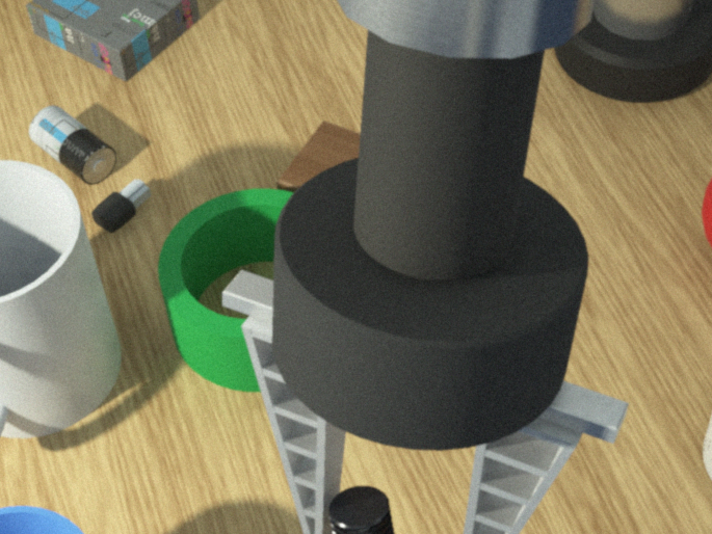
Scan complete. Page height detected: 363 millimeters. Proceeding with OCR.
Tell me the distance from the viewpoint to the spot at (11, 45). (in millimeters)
I'd estimate 892 millimeters.
